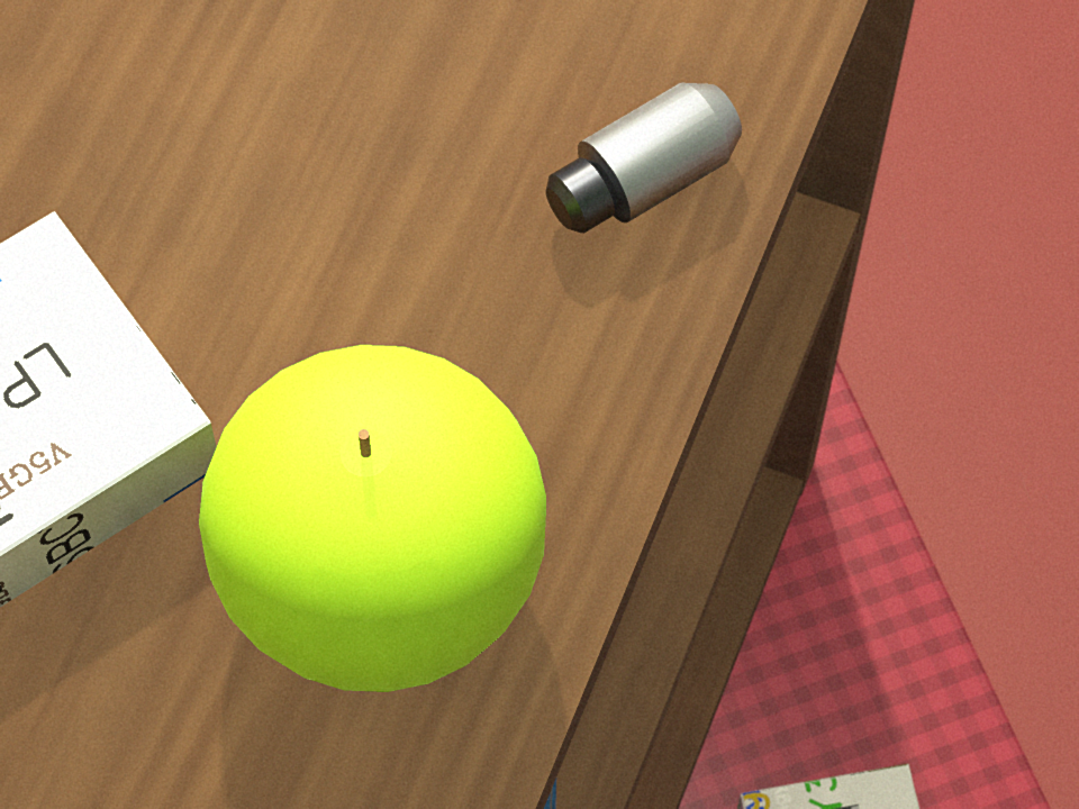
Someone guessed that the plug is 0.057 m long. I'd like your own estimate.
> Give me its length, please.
0.054 m
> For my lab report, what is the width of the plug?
0.024 m
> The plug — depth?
0.745 m
